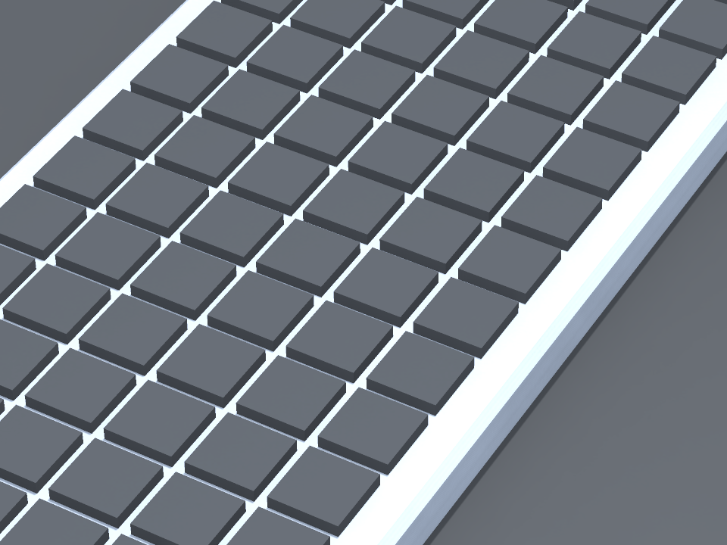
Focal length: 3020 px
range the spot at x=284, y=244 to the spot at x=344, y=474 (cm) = 7
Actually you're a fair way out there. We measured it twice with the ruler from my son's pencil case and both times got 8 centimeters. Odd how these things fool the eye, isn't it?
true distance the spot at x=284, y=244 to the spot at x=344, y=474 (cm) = 8
